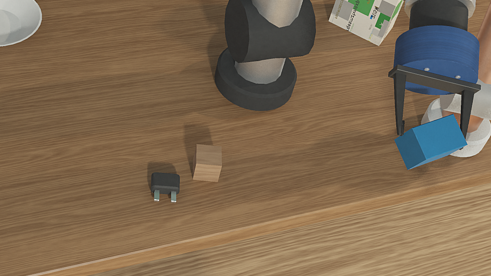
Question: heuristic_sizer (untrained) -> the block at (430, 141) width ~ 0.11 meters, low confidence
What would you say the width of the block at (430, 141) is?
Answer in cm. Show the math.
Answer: Distance from the camera ≈ 73.5 cm
Edges: (424, 123), (437, 159)
Apparent size = √((437 - 424)² + (159 - 123)²) = 38 px
Focal length ≈ 760 px
Physical size = distance from the camera · apparent size / focal length = 73.5 · 38 / 760 = 3.7 cm
